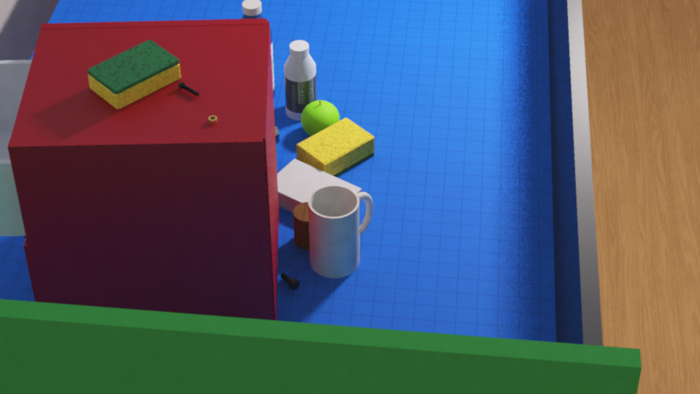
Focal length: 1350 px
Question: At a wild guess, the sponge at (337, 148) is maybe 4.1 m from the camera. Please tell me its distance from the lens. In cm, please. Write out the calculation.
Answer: True span ≈ 7.5 cm
Opposite edges: (324, 128), (347, 170)
Apparent span = √((347 − 324)² + (170 − 128)²) = 48 px
Depth = focal length × true span ÷ apparent span = 1350 × 7.5 ÷ 48 = 210.9 cm
